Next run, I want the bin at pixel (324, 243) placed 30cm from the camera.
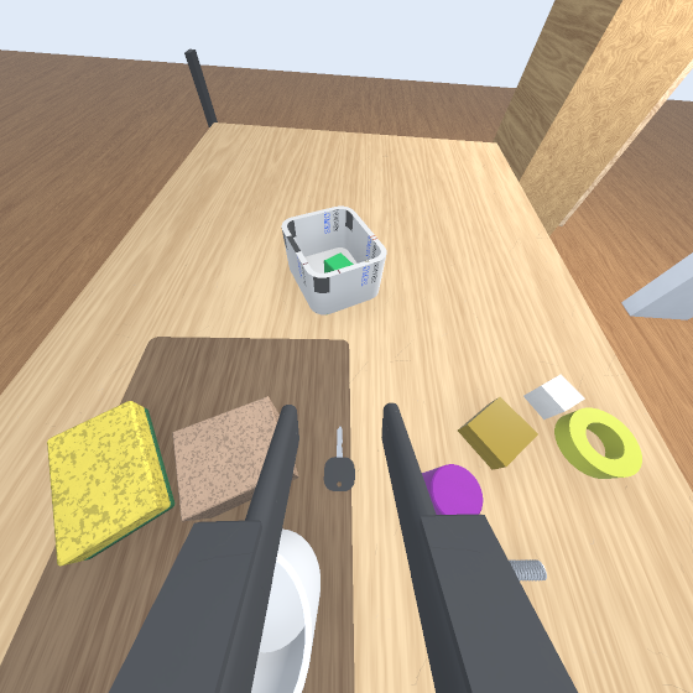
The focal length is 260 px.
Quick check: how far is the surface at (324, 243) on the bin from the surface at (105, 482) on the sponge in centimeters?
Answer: 33.3cm.
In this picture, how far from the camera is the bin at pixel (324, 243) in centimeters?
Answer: 36.2cm.
